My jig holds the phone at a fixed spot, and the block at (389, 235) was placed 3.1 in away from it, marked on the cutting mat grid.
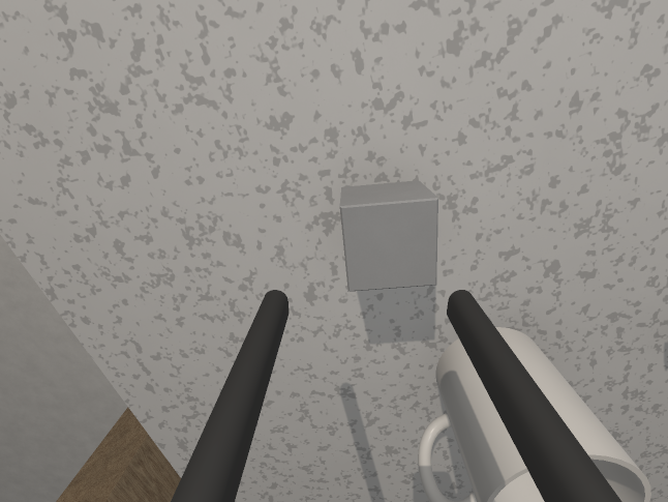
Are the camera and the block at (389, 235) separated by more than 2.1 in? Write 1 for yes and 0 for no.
1
